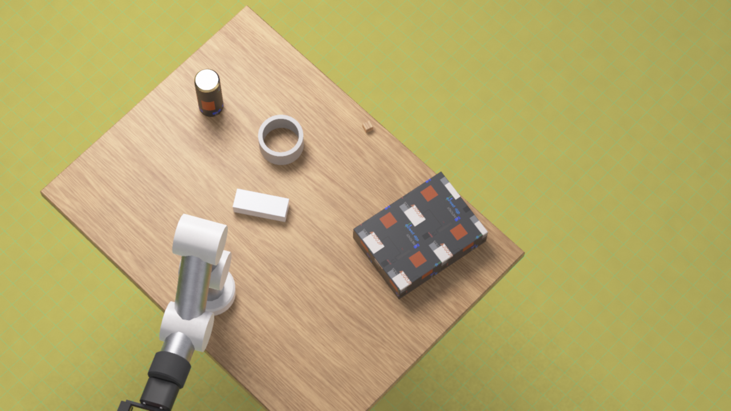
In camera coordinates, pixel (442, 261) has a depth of 384 cm.
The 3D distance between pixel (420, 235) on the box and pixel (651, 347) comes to 108 cm.
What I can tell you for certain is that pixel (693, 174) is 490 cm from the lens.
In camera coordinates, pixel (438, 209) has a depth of 390 cm.
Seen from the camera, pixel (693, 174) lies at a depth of 490 cm.
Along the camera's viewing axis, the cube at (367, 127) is 401 cm out.
